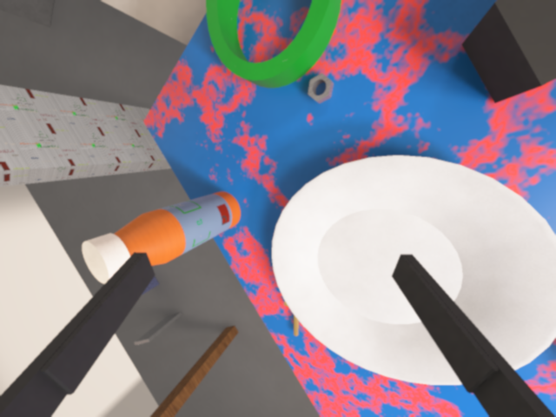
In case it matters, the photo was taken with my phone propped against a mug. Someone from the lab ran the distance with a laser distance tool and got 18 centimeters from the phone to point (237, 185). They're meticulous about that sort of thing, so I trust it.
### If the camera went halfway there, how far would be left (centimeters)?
9

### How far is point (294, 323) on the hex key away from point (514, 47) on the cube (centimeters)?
21.5

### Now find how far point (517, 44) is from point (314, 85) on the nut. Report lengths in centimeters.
8.5

